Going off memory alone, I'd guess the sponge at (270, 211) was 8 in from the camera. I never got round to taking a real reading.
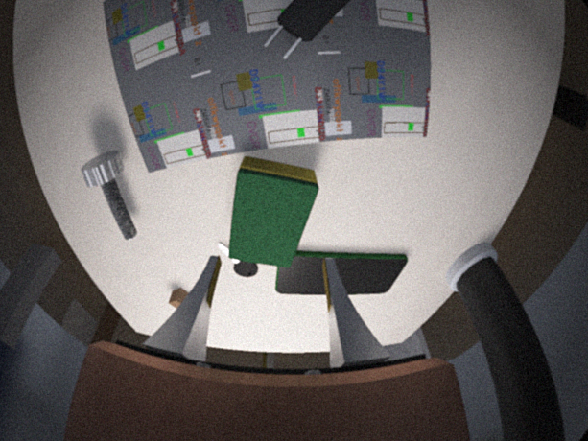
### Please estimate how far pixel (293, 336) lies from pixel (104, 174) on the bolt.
Roughly 14 in.

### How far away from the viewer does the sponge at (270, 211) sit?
Roughly 6 in.

